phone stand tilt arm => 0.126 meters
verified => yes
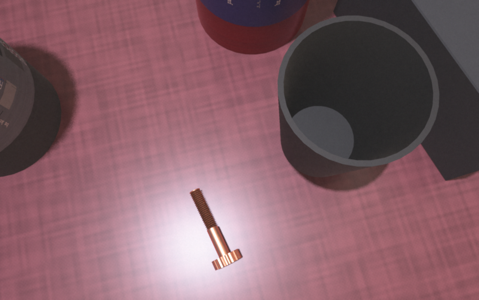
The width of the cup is 0.081 meters.
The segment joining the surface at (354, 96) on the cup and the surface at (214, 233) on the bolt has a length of 0.131 meters.
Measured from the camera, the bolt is 0.26 meters away.
